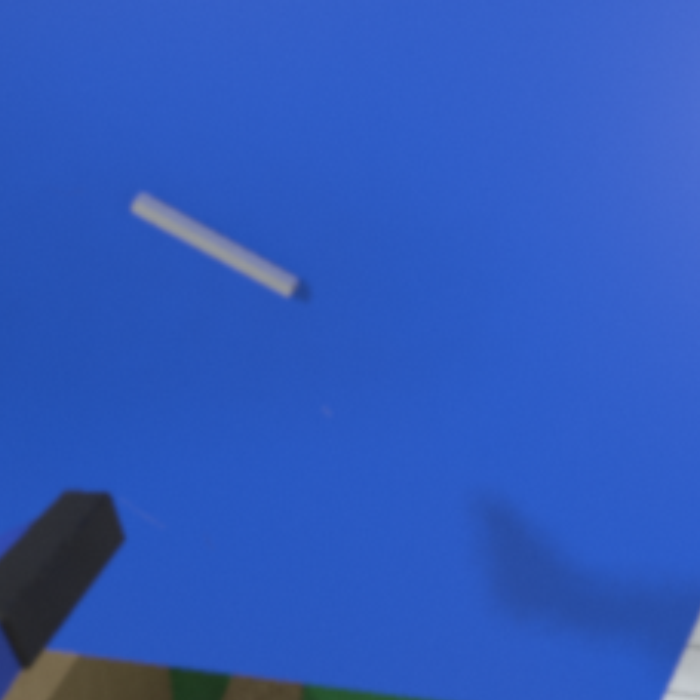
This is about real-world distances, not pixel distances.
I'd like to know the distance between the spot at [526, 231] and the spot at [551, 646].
0.158 m

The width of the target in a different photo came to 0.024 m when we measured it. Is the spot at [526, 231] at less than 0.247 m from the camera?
yes

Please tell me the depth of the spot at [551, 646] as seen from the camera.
0.225 m

